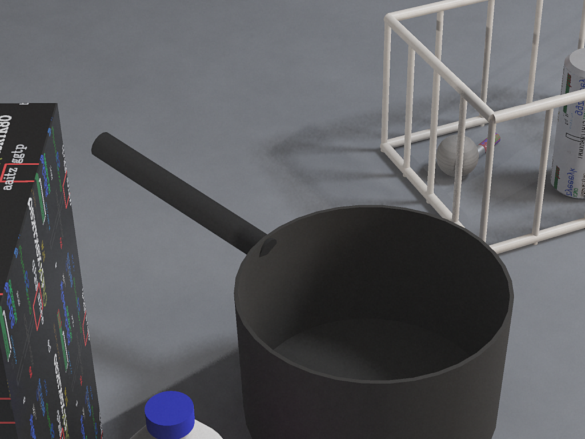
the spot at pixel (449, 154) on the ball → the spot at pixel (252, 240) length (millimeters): 304
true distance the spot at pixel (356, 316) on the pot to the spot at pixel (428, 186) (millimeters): 181
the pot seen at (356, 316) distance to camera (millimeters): 1116
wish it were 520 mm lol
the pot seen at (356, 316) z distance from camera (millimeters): 1116
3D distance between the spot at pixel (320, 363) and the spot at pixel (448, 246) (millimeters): 138
